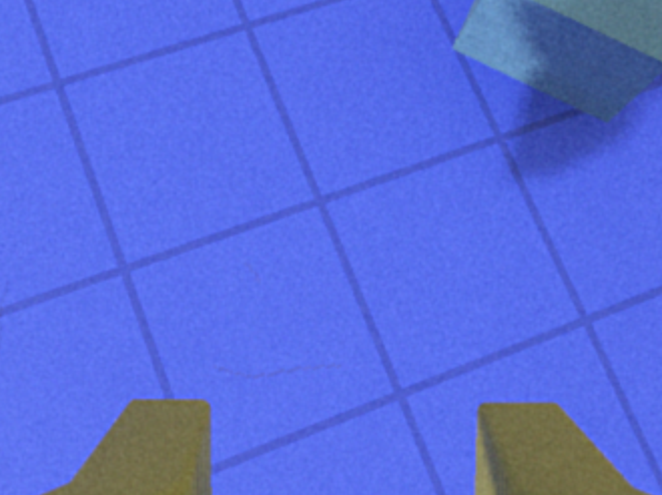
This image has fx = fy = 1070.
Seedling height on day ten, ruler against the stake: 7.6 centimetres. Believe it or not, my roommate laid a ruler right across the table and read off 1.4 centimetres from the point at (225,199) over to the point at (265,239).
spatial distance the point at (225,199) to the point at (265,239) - 1.4 centimetres
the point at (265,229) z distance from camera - 26.1 centimetres
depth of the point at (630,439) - 26.1 centimetres
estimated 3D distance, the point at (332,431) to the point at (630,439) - 7.2 centimetres
